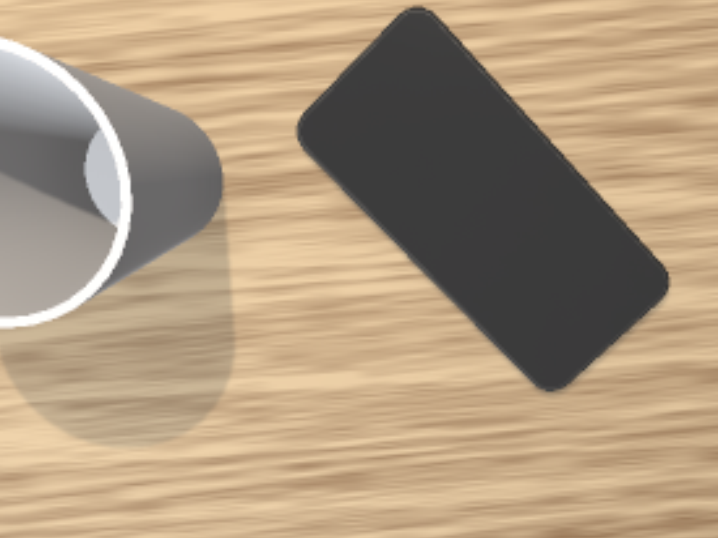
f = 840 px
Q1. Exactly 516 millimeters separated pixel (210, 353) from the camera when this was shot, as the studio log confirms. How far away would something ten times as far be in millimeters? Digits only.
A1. 5160

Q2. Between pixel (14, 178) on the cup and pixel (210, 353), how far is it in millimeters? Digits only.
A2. 134

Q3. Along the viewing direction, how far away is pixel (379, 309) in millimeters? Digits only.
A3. 494

